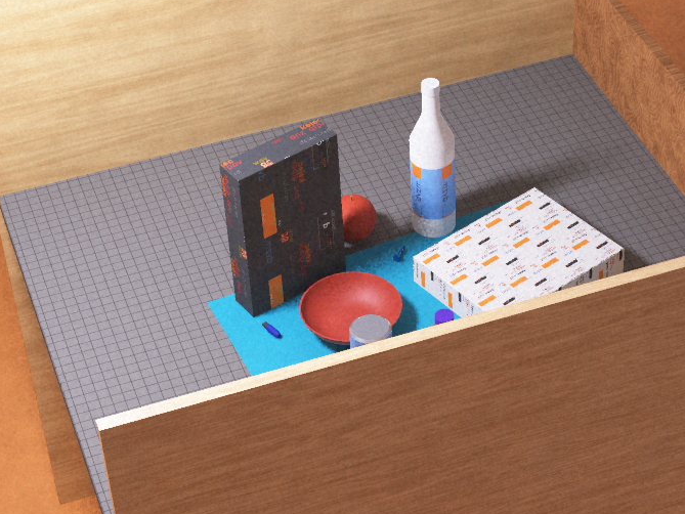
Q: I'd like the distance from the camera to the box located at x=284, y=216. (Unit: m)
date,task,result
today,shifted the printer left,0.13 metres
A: The box located at x=284, y=216 is at a depth of 3.07 metres.
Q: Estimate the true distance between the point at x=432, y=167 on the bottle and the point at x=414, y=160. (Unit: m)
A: A straight line from the point at x=432, y=167 on the bottle to the point at x=414, y=160 would be 0.03 metres long.
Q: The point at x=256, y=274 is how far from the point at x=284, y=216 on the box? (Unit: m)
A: The 3D distance between the point at x=284, y=216 on the box and the point at x=256, y=274 comes to 0.11 metres.
